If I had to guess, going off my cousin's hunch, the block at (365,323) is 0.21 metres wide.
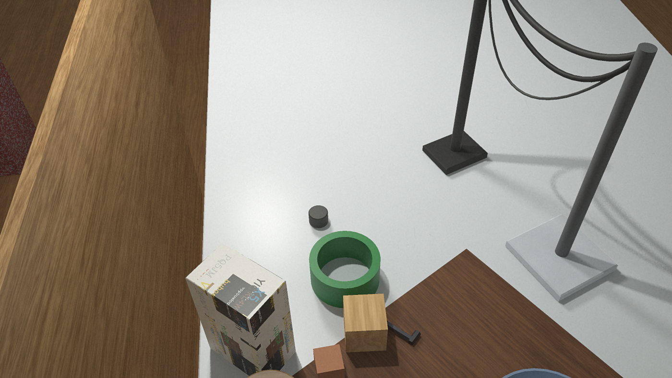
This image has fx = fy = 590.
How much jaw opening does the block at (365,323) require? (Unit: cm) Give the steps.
Distance from the camera ≈ 73.2 cm
Edges: (344, 324), (386, 321)
Span in the image = sqrt((386 - 344)^2 + (324 - 321)^2) = 42 px
Physical span = distance from the camera * span in the image / focal length = 73.2 * 42 / 590 = 5.2 cm
